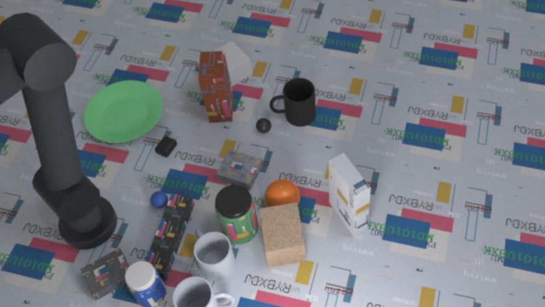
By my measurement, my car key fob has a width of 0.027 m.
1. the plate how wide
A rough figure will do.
0.2 m, roughly.
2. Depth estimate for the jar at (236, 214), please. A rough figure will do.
It's about 1.3 m away.
